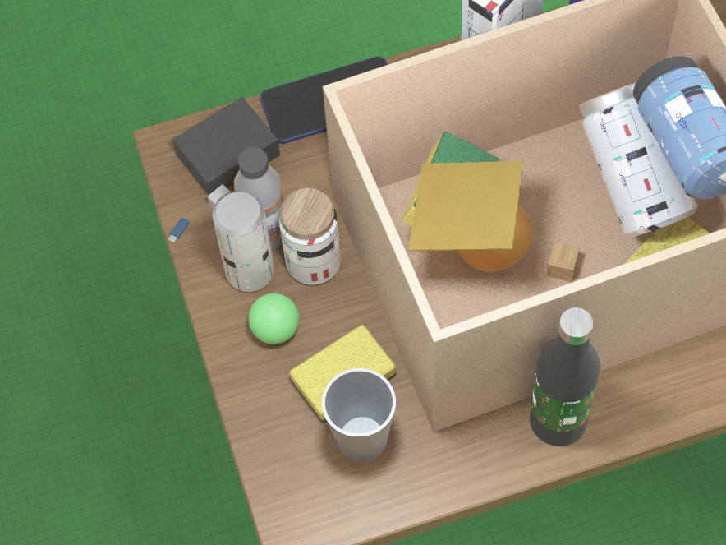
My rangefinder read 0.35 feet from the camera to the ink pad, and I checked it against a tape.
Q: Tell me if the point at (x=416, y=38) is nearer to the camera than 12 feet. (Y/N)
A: Y.
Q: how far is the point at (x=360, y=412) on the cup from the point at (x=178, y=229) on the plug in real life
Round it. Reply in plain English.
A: In the real scene, the point at (x=178, y=229) on the plug and the point at (x=360, y=412) on the cup are separated by 1 foot, point to point.
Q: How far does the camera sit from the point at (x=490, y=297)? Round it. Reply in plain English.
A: The distance from the camera to the point at (x=490, y=297) is 6 feet.
